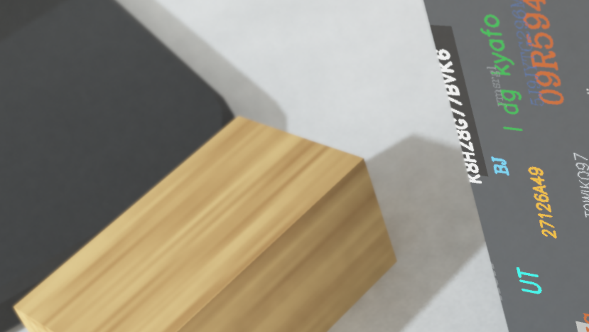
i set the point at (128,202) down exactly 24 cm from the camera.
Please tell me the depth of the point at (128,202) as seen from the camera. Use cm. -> 24 cm.
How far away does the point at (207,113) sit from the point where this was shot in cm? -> About 25.8 cm.
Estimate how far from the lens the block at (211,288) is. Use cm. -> About 19 cm.
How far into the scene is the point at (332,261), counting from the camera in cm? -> About 20.6 cm.
